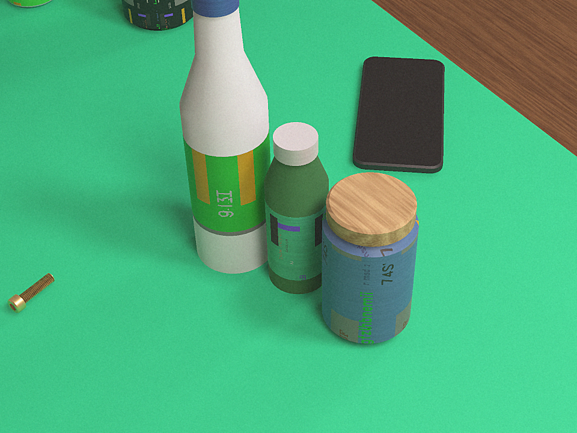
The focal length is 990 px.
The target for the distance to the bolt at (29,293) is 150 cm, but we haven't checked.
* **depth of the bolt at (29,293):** 72 cm
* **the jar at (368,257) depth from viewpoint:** 62.3 cm
